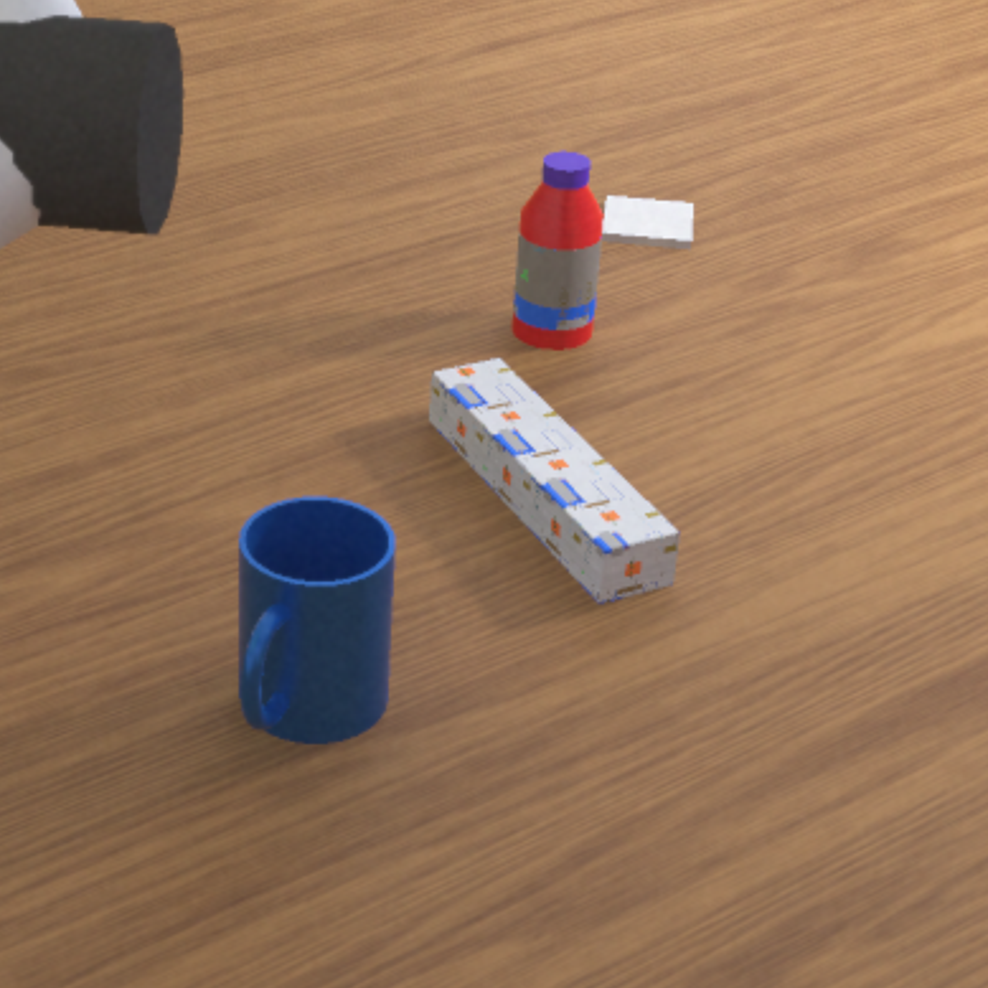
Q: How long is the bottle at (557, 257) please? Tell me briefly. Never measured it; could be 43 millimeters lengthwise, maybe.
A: Somewhere around 130 millimeters.
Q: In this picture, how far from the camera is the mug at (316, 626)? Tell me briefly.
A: Maybe 980 millimeters.
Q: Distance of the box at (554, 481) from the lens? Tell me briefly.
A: 1157 millimeters.
